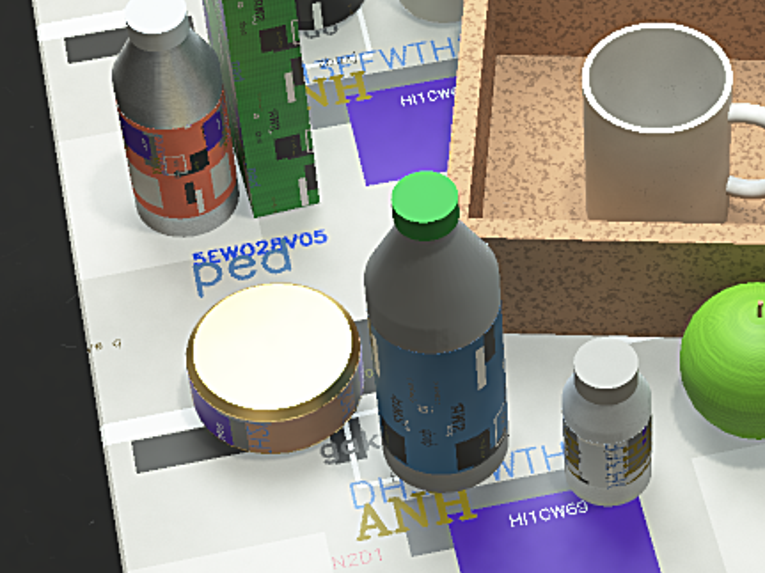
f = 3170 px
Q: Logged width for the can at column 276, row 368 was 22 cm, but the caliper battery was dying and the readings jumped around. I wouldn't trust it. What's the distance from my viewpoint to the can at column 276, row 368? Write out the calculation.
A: Actual size ≈ 8.3 cm
Endpoints: (189, 378), (360, 359)
Apparent size = √((360 − 189)² + (378 − 359)²) = 172 px
Depth = focal length × actual size ÷ apparent size = 3170 × 8.3 ÷ 172 = 153.0 cm
